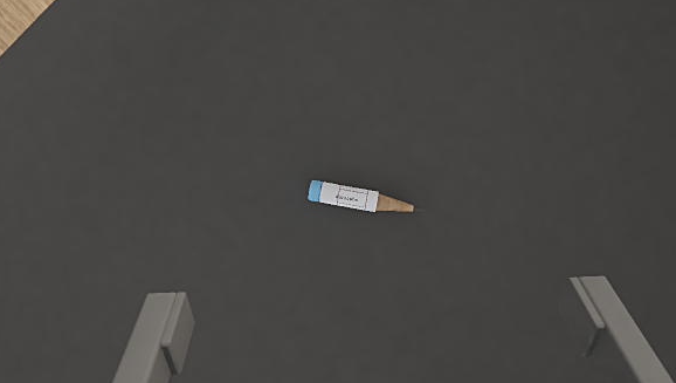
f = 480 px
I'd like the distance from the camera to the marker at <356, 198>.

Estimated at 0.35 meters.

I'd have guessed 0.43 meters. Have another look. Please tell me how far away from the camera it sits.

Looks like 0.35 meters.

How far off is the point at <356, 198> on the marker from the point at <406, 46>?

My estimate is 0.12 meters.

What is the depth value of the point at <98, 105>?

That's 0.38 meters.

